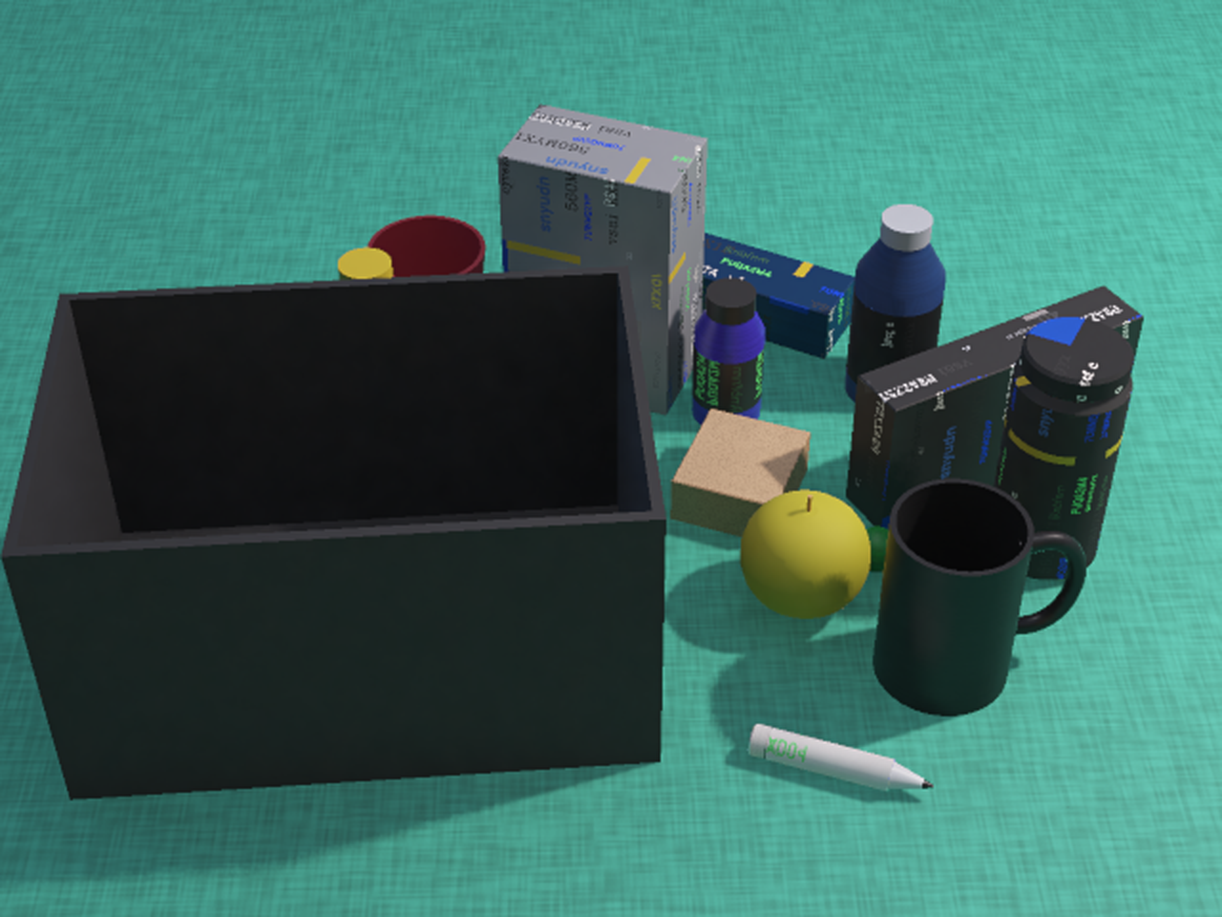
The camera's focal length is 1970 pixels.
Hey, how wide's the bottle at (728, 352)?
41 mm

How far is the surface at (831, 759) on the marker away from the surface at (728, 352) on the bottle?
280 mm

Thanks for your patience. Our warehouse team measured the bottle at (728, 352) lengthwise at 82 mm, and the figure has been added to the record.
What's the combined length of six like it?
492 mm

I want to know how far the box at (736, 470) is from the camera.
1131 mm

